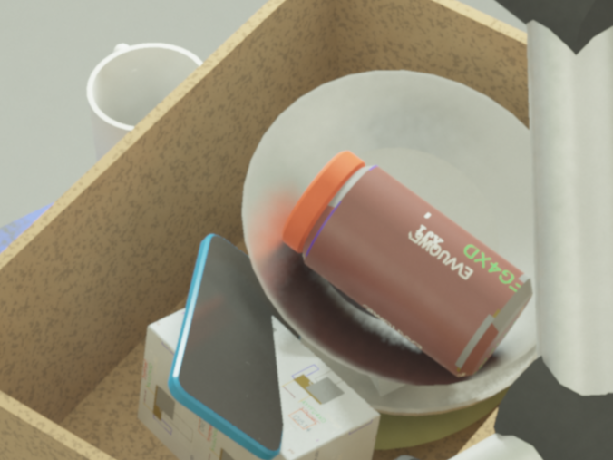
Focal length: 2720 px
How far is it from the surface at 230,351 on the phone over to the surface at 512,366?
0.22 meters
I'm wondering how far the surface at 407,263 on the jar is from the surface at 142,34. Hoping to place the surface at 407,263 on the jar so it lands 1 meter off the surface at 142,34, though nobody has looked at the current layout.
1.49 meters
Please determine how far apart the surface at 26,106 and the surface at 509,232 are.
1.35 meters
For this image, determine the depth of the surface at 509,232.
1.62 meters
